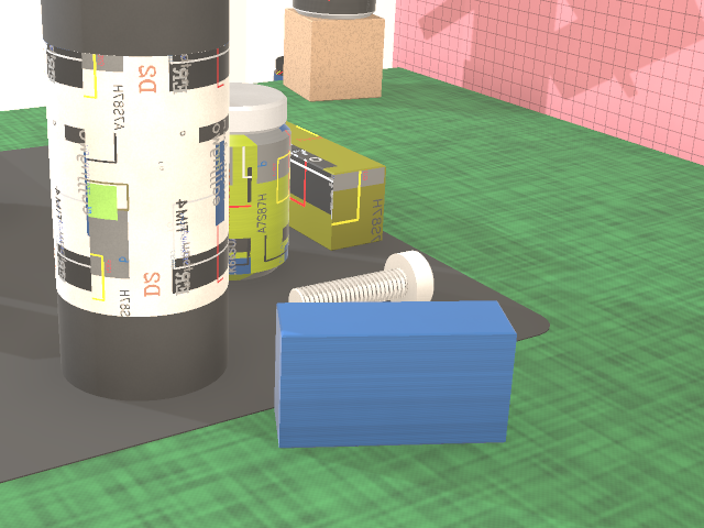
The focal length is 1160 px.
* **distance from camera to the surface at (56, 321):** 57.2 cm
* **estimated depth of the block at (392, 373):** 46.3 cm
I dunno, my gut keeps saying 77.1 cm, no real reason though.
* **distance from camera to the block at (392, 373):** 46.3 cm
